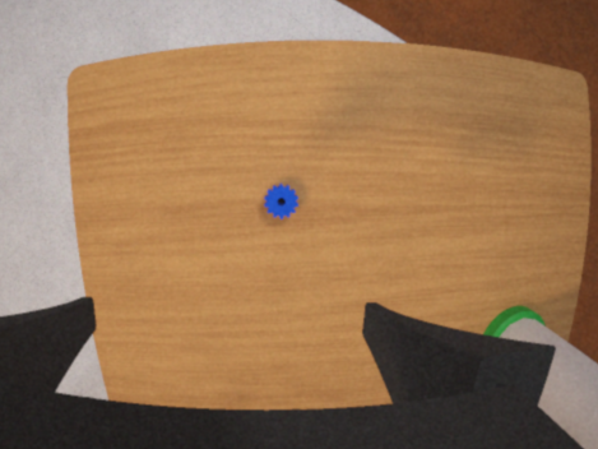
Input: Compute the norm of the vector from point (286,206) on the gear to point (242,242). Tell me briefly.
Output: It comes to 5.8 cm.
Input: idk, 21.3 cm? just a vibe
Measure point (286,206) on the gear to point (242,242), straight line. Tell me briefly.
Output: About 5.8 cm, straight-line.
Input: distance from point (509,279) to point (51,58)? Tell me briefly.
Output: 54.8 cm or so.
